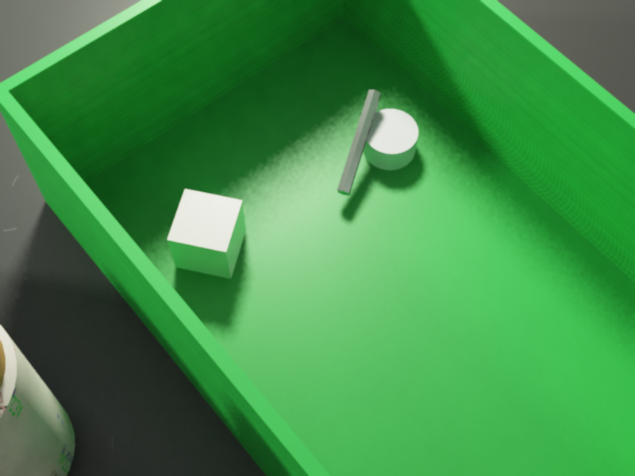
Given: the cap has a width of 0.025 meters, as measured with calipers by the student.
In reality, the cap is 0.025 meters wide.
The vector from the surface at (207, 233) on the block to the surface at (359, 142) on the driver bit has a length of 0.093 meters.
